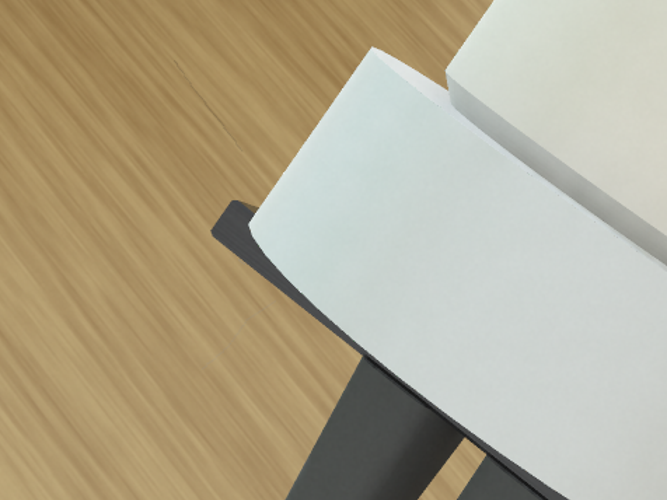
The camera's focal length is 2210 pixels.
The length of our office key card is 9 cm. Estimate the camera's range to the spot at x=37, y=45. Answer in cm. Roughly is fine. 76 cm
